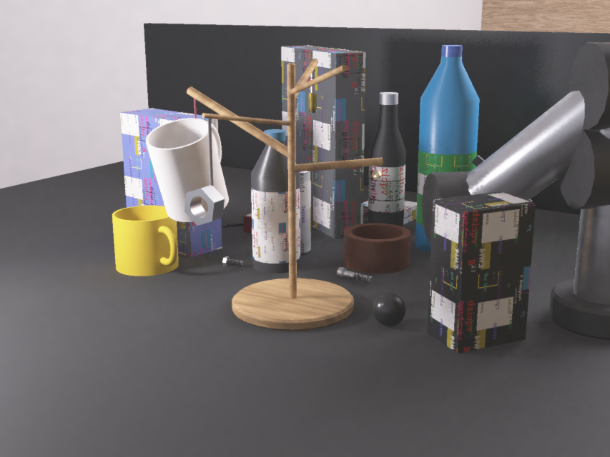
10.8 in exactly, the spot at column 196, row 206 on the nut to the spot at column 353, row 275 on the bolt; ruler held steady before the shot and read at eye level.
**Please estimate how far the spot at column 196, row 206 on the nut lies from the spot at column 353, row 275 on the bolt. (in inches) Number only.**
10.8

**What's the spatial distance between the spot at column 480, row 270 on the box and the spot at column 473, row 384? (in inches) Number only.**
4.7

